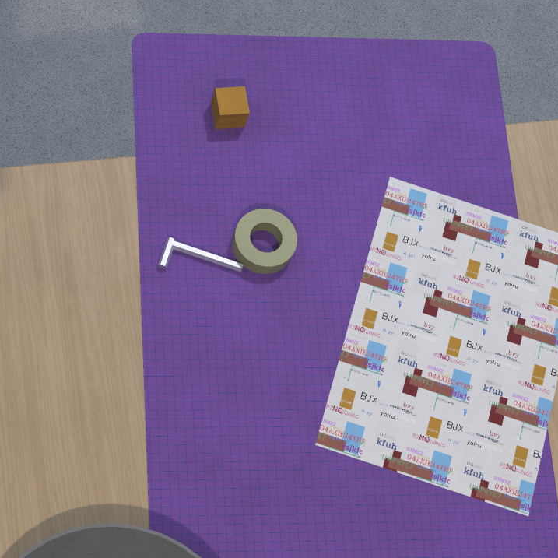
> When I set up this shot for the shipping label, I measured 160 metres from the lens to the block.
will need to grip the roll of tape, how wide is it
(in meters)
About 0.06 metres
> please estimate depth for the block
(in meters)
That 160 metres doesn't fit this picture. I'd estimate 1.5 metres.
